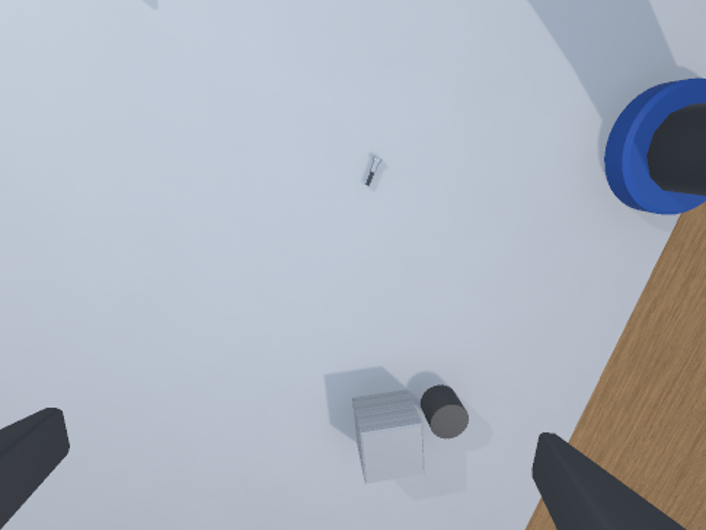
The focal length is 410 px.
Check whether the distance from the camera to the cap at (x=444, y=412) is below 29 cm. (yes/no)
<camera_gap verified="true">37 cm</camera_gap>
no
